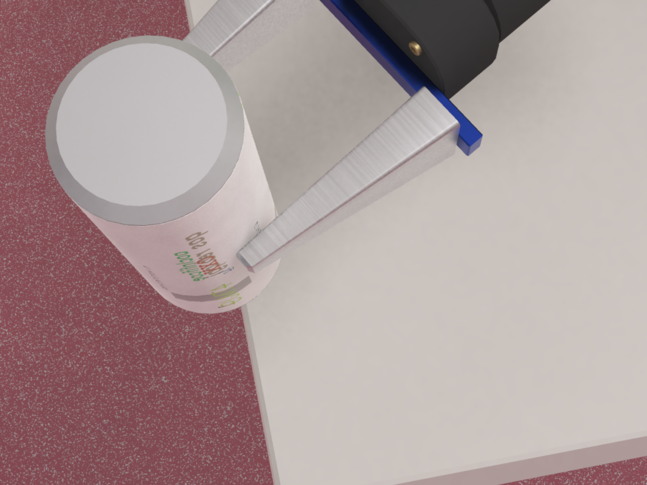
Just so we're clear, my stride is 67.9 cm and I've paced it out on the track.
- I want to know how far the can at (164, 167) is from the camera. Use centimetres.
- Looks like 30.2 cm.
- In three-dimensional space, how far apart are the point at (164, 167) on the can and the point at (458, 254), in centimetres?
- Roughly 29.1 cm in a straight line.
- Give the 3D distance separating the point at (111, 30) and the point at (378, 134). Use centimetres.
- approx 143.6 cm
